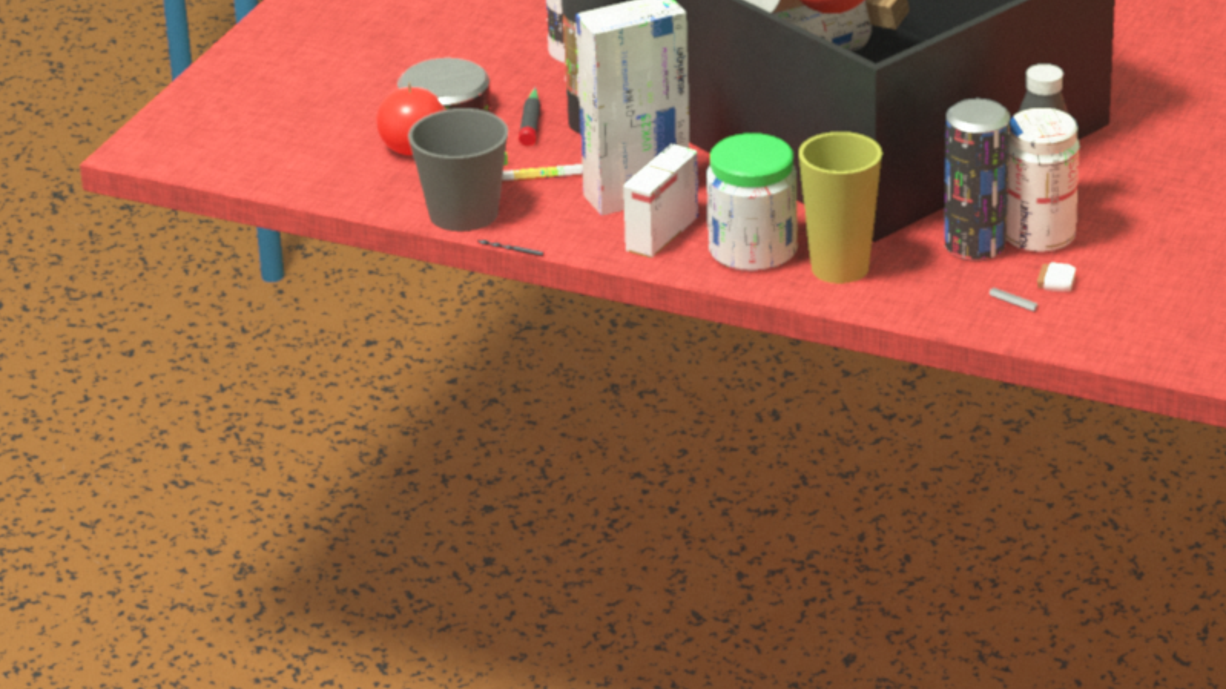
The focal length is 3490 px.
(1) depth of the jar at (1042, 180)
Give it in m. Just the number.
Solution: 2.96
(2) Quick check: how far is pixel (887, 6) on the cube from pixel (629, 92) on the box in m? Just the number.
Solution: 0.34
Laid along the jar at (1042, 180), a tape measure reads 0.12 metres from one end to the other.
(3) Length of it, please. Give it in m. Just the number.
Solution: 0.12
